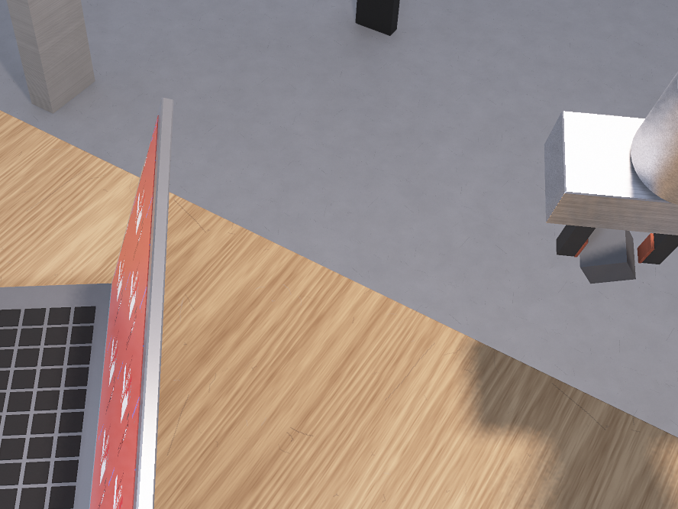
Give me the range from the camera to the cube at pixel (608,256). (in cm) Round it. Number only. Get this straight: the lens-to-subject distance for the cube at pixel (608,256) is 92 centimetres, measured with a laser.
92
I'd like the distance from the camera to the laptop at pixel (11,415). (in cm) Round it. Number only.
90
